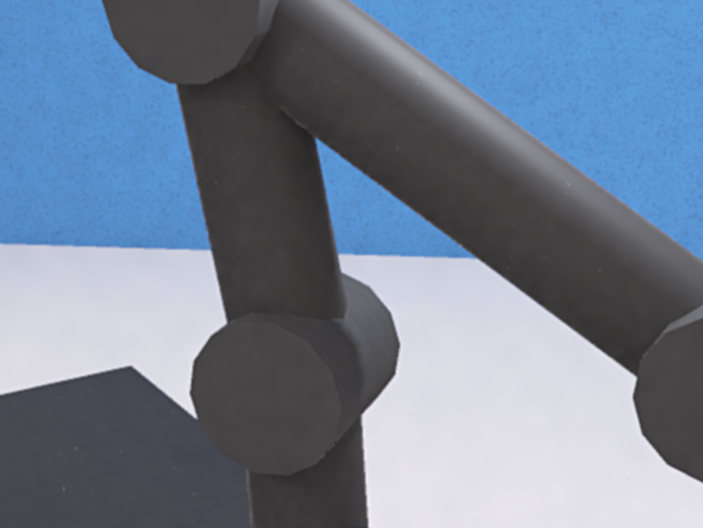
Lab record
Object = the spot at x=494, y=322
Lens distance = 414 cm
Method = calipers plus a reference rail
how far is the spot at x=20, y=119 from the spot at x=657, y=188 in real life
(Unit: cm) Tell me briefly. From the spot at x=657, y=188 to the spot at x=20, y=119 it is 212.6 centimeters.
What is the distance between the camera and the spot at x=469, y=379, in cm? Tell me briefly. Relative to the camera, the spot at x=469, y=379 sits at a depth of 373.1 centimeters.
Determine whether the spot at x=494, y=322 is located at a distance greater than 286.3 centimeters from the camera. Yes
